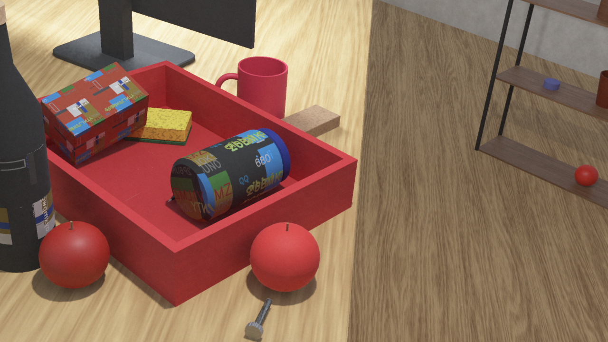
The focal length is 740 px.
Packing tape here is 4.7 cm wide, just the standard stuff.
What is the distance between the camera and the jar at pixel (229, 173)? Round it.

about 92 cm

